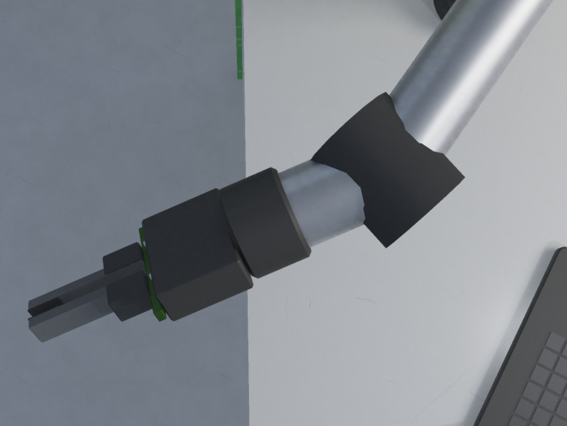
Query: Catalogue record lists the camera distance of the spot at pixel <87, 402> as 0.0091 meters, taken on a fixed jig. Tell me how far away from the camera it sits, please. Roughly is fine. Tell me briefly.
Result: That 0.0091 meters doesn't fit this picture. I'd estimate 1.61 meters.
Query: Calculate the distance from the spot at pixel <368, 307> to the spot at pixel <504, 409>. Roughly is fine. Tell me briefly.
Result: Just about 0.17 meters.
